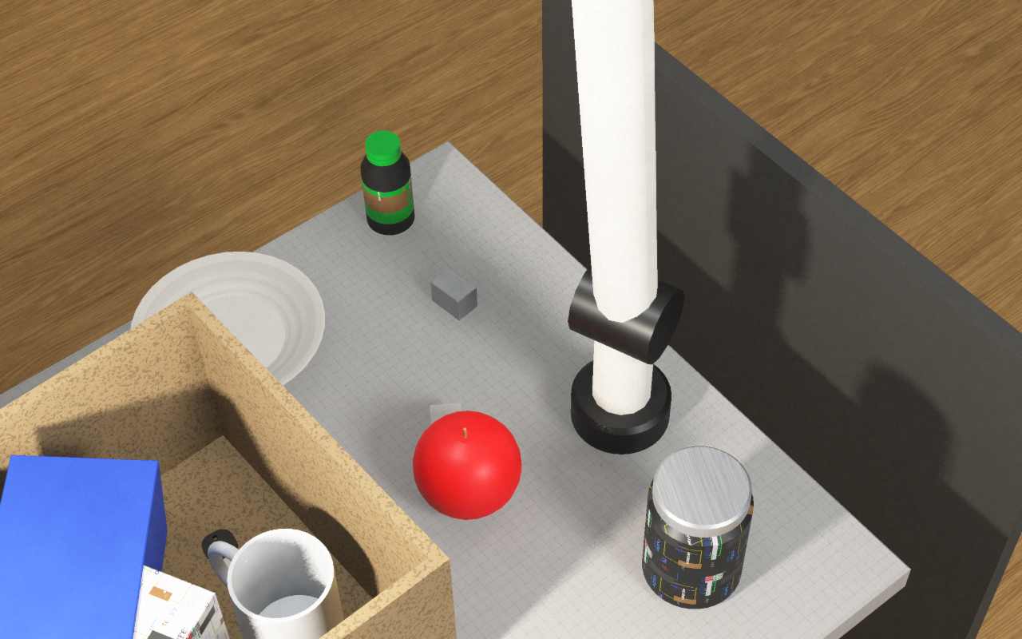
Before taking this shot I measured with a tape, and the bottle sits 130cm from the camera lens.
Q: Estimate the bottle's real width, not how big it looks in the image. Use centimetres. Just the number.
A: 3.8
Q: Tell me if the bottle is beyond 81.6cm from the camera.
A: yes
